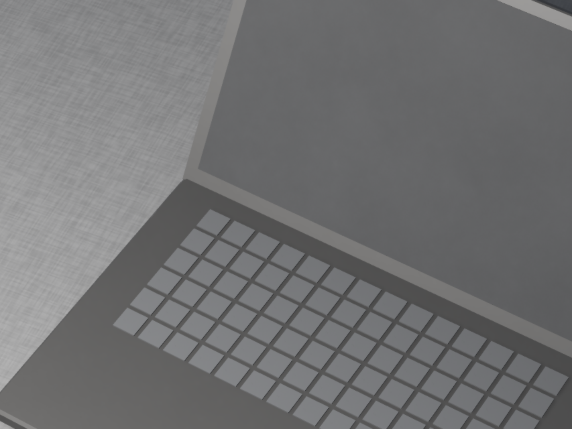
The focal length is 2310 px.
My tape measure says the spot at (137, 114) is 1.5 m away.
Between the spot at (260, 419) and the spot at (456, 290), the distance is 0.15 m.
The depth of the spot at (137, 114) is 1.5 m.
